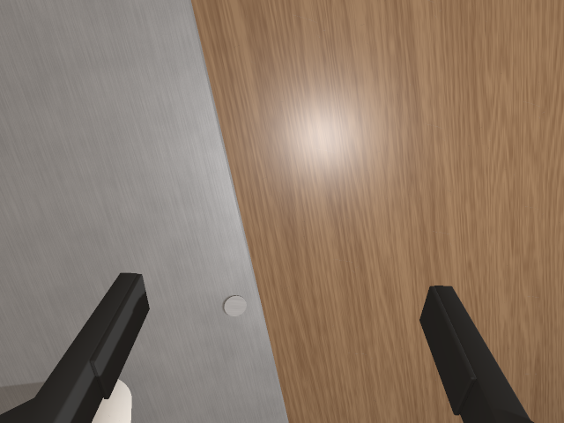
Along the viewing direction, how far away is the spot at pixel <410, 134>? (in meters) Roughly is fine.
About 1.06m.
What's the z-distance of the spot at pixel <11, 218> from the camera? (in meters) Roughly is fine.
About 0.3m.
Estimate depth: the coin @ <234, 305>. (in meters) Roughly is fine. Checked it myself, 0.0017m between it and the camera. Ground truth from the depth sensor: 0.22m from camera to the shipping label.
It looks closer to 0.36m, so I'd double-check that 0.0017m.
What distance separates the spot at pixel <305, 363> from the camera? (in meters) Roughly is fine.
About 1.16m.
